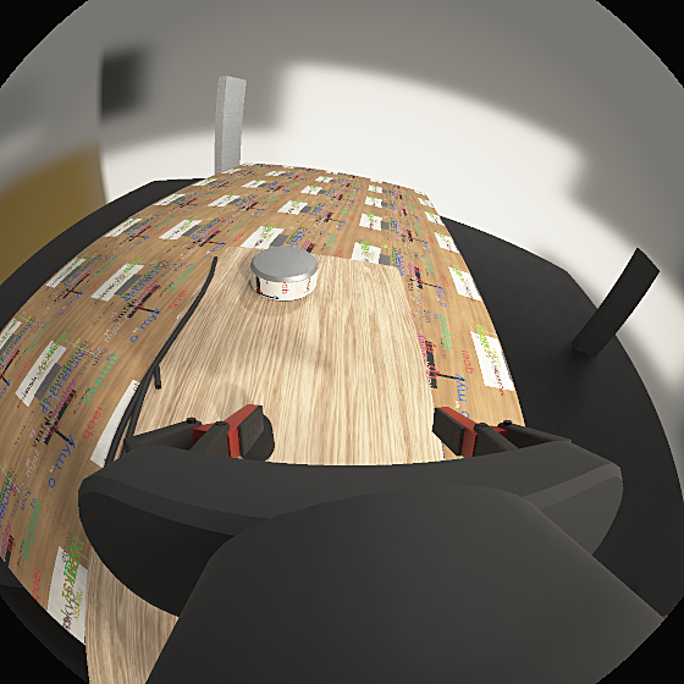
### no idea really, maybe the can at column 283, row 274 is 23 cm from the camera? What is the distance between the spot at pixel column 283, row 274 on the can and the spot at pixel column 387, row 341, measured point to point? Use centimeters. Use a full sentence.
The Euclidean distance from the spot at pixel column 283, row 274 on the can to the spot at pixel column 387, row 341 measures 13.9 cm.

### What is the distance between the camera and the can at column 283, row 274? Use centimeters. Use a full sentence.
Measured from the camera, the can at column 283, row 274 is 28.8 cm away.

